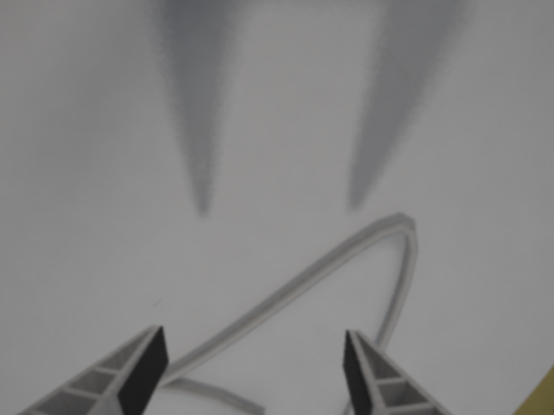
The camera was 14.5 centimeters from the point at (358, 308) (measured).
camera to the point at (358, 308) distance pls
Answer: 14.5 centimeters
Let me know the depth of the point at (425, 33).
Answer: 12.7 centimeters
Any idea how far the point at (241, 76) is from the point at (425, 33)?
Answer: 8.2 centimeters
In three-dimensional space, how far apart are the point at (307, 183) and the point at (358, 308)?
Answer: 6 centimeters
